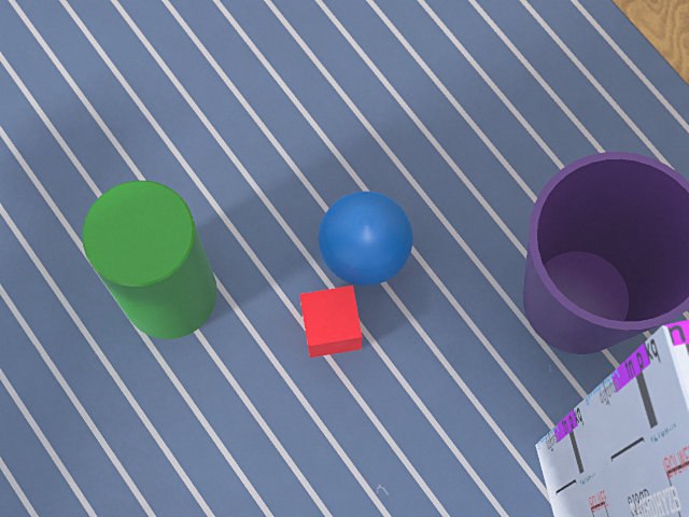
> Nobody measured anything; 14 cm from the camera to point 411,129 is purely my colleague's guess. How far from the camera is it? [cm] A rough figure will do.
53
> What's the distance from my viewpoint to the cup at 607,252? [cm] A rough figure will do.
50
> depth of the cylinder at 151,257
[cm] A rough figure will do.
42
